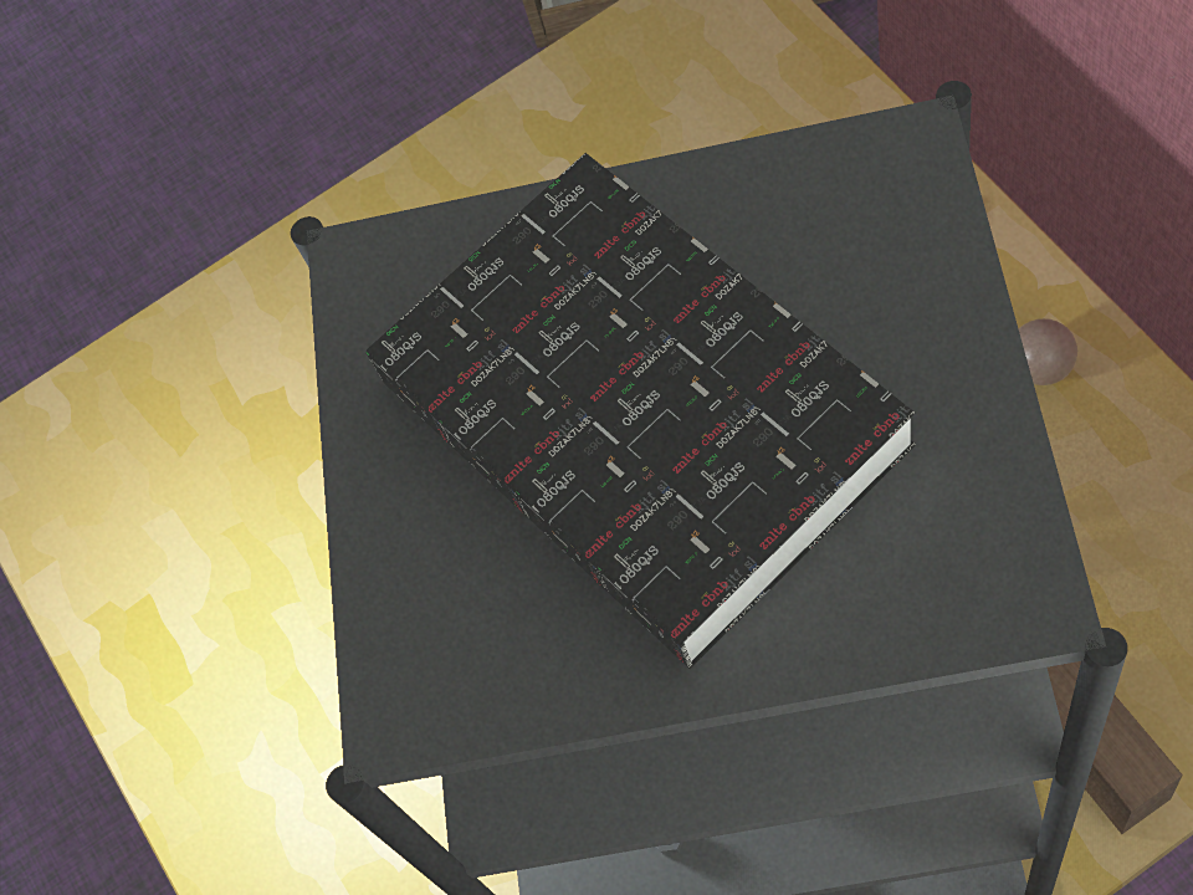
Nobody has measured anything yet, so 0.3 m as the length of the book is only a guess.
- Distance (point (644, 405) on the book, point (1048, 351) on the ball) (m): 0.735
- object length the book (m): 0.224
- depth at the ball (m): 1.473
